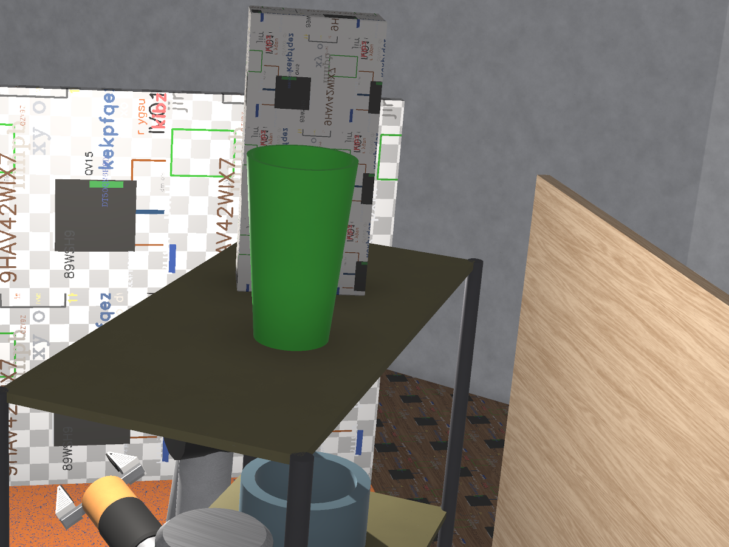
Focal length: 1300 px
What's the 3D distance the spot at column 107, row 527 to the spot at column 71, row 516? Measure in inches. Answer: 3.2 inches
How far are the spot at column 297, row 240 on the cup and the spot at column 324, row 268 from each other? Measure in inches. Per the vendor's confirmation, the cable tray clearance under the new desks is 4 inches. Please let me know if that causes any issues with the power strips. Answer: 1 inch
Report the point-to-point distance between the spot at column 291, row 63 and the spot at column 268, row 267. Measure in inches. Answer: 5.7 inches
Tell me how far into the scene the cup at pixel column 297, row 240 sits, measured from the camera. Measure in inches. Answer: 29.3 inches
